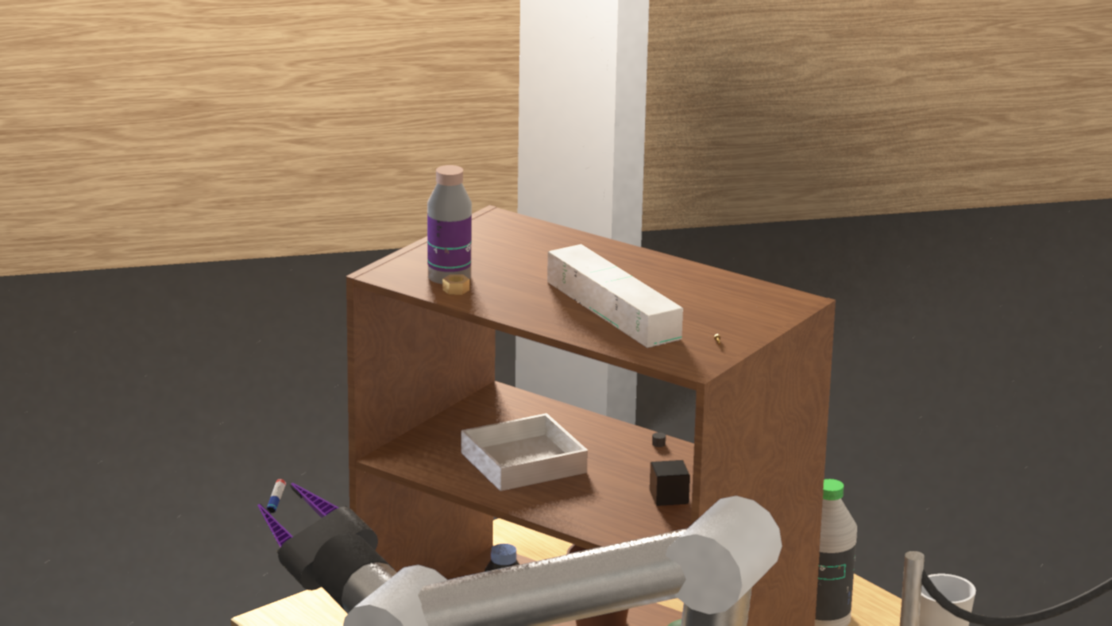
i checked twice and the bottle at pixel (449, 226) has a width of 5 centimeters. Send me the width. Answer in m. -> 0.05
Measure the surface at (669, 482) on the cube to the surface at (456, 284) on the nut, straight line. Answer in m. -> 0.34
